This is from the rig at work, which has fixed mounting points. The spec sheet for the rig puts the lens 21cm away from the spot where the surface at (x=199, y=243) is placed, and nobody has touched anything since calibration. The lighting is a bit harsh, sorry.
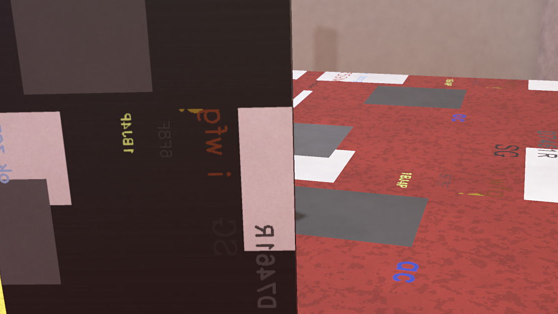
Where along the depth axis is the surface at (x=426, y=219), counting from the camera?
approximately 45.2cm
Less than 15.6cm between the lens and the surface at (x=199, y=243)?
no
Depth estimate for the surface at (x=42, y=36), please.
approximately 19.2cm
